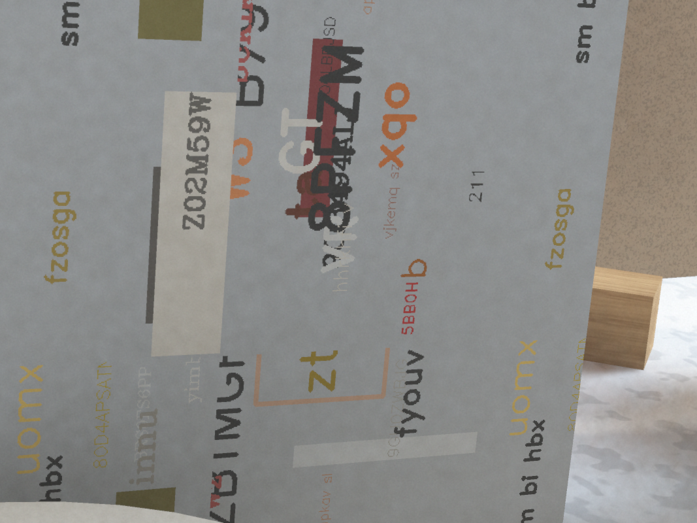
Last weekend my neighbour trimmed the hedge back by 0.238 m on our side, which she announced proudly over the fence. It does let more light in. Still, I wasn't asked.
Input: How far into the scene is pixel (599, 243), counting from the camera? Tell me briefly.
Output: The depth at pixel (599, 243) is 0.464 m.
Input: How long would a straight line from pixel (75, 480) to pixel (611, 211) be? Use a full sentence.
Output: A straight line from pixel (75, 480) to pixel (611, 211) would be 0.268 m long.
